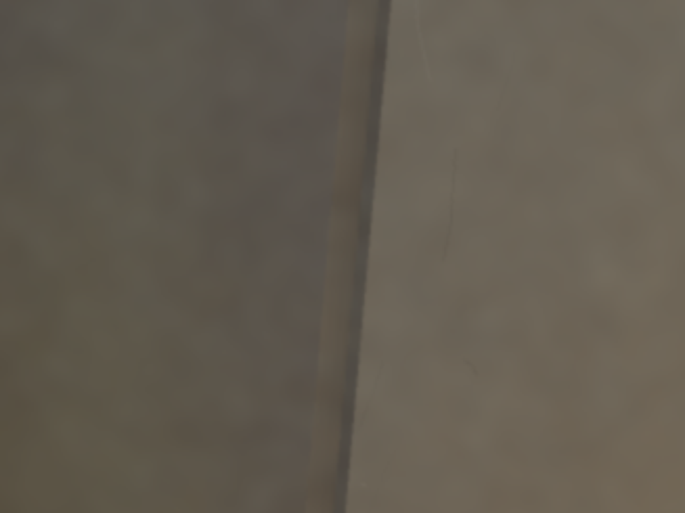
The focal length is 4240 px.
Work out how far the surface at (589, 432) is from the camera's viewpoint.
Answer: The surface at (589, 432) sits about 94.4 cm away.
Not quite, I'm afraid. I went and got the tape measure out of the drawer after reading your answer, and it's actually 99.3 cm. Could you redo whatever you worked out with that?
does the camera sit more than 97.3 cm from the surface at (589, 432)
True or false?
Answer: true
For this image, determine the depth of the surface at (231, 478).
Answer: 95.2 cm.
